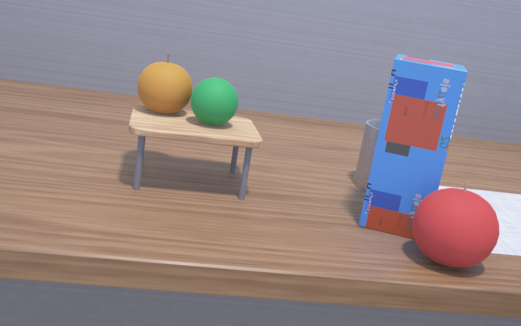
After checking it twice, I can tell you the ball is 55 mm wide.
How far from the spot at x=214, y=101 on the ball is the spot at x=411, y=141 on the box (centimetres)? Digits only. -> 22.5
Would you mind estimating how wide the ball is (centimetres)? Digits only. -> 5.5
